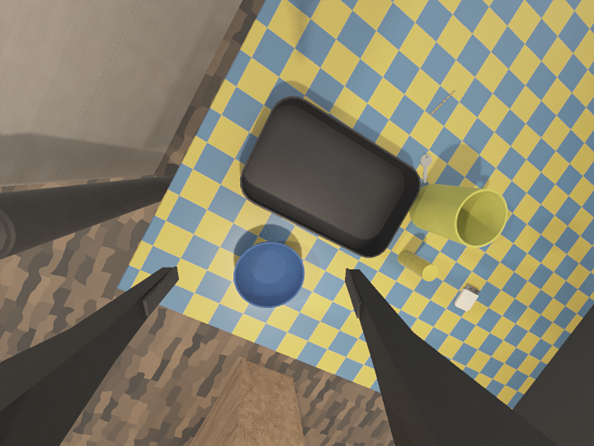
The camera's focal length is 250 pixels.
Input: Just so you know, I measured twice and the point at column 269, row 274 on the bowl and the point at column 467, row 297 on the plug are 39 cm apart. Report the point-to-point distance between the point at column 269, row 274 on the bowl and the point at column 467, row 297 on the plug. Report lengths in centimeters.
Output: 39
